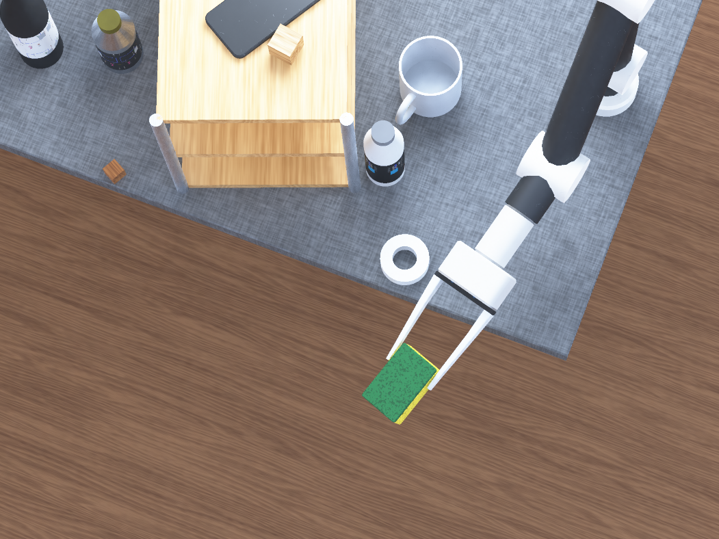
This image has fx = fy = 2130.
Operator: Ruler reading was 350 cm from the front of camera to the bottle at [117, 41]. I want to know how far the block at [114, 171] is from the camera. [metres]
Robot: 3.55m.
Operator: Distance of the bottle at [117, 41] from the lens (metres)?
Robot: 3.5m.
